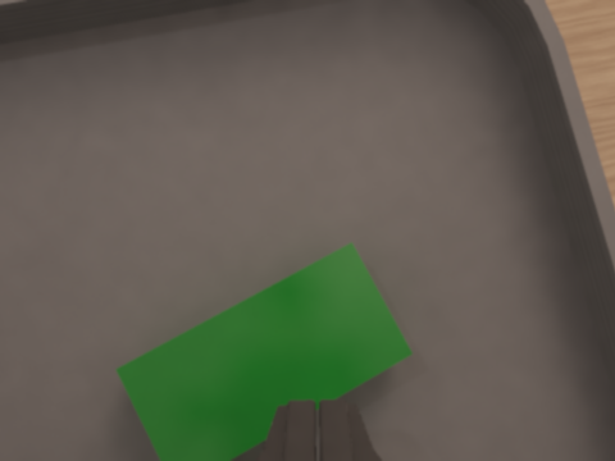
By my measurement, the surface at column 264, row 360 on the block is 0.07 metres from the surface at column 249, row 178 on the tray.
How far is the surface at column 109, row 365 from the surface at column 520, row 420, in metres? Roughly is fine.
0.16 metres
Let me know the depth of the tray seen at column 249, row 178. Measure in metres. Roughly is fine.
0.18 metres
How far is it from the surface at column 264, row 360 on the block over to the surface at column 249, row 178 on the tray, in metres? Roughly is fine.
0.07 metres
